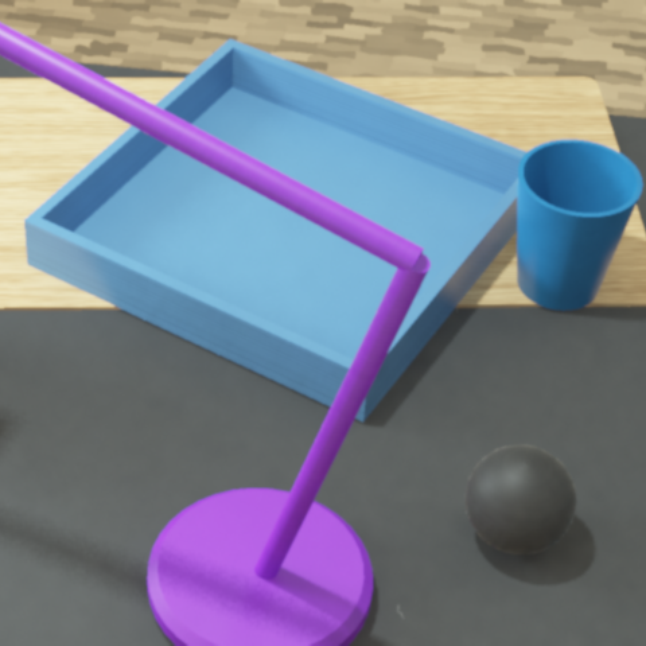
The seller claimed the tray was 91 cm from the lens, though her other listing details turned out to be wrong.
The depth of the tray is 106 cm.
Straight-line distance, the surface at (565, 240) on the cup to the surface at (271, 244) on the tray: 19 cm.
